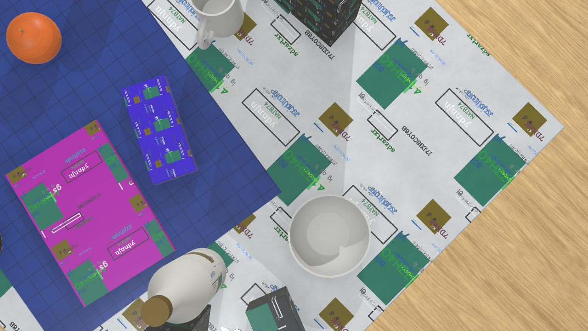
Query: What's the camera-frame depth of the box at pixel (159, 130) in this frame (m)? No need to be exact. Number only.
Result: 0.87
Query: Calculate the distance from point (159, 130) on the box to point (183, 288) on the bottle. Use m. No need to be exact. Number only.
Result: 0.3
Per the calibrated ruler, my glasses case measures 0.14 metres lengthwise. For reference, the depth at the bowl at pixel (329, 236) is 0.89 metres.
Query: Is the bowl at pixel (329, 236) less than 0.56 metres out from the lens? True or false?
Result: False
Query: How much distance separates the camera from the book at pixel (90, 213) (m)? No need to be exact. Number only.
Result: 0.88
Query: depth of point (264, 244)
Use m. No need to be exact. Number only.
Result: 0.89
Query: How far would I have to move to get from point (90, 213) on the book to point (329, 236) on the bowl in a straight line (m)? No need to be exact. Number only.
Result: 0.38
